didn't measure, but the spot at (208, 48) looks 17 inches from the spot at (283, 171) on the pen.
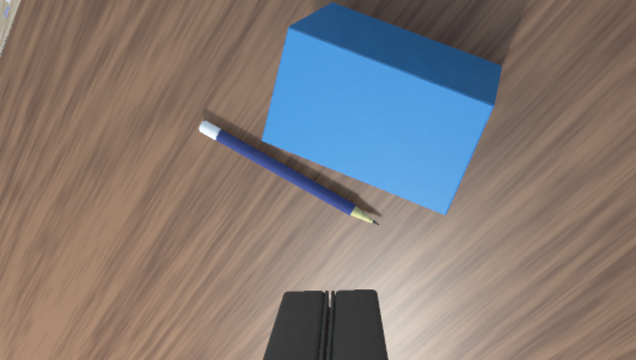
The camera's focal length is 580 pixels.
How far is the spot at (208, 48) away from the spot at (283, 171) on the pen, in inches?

4

